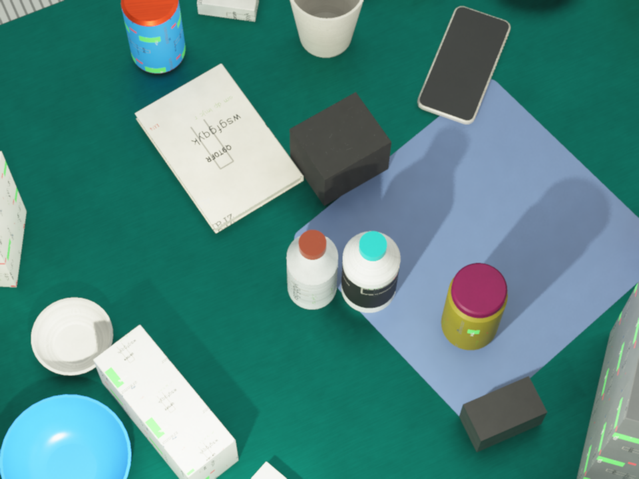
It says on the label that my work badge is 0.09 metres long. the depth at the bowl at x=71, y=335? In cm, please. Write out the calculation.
True size ≈ 7.9 cm
Edge pixels: (40, 313), (98, 355)
Apparent size = √((98 − 40)² + (355 − 313)²) = 72 px
Focal length ≈ 1580 px
Distance = focal length × true size ÷ apparent size = 1580 × 7.9 ÷ 72 = 173.4 cm
